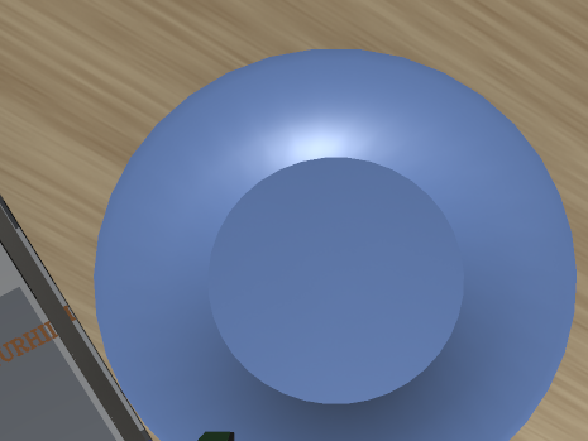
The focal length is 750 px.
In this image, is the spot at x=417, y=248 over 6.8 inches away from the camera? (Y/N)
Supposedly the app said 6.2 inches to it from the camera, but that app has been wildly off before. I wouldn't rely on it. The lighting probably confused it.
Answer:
Y
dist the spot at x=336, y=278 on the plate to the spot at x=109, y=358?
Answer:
2.8 inches
